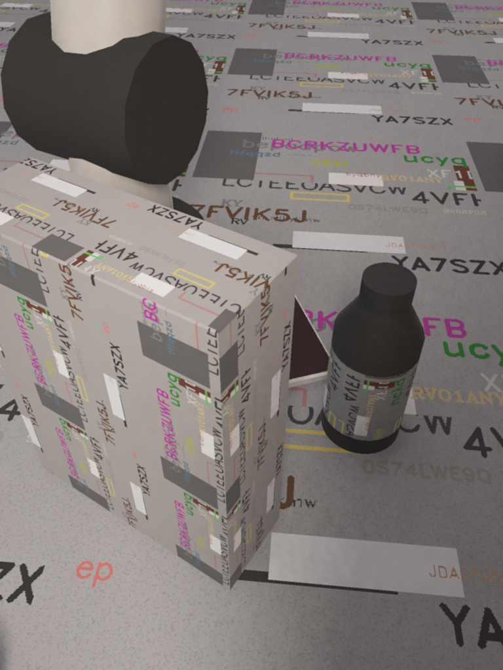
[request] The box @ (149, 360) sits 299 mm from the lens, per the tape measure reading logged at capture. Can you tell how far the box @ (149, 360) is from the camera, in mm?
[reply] 299 mm
